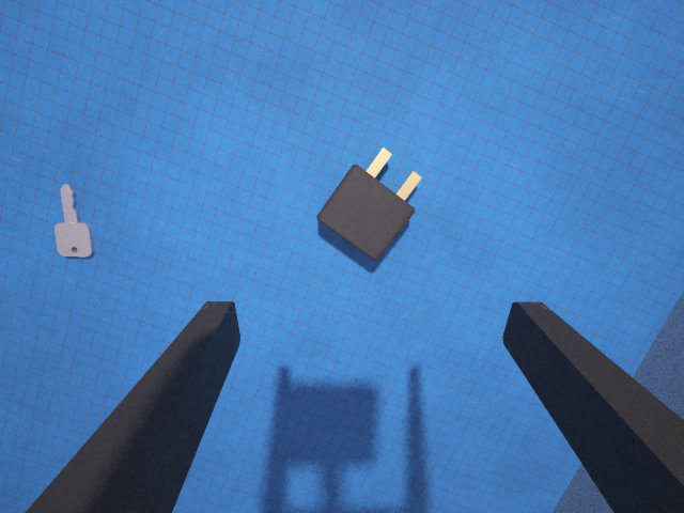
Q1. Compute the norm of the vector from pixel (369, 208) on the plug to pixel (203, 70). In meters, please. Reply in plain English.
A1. Measured point to point, pixel (369, 208) on the plug and pixel (203, 70) are 0.124 meters apart.

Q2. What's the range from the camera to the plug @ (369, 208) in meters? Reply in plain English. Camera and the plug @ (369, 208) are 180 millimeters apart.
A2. Seen from the camera, the plug @ (369, 208) lies at a depth of 0.18 meters.

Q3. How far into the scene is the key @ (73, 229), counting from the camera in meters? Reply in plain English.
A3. In camera coordinates, the key @ (73, 229) has a depth of 0.196 meters.

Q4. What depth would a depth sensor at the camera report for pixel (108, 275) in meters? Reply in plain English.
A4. The depth of pixel (108, 275) is 0.205 meters.

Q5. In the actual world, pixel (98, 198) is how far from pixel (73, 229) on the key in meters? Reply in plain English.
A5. Measured point to point, pixel (73, 229) on the key and pixel (98, 198) are 0.025 meters apart.

